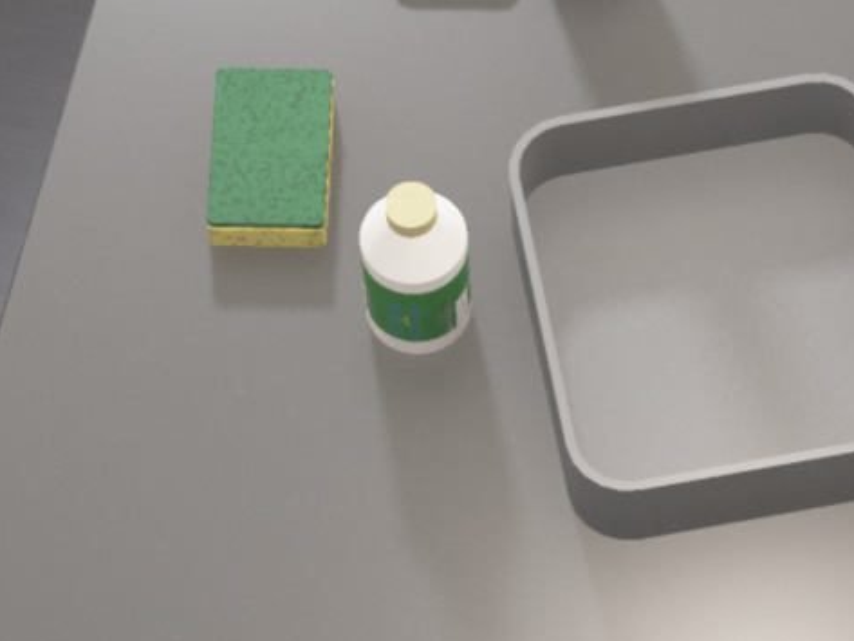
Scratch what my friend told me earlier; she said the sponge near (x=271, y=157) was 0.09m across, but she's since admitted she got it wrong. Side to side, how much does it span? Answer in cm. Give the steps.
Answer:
Distance from the camera: about 400.0 cm
Opposite edges: (212, 153), (329, 160)
Size in the image = sqrt((329 - 212)^2 + (160 - 153)^2) = 117 px
Focal length: about 6680 px
Physical size = distance from the camera * size in the image / focal length = 400.0 * 117 / 6680 = 7.0 cm
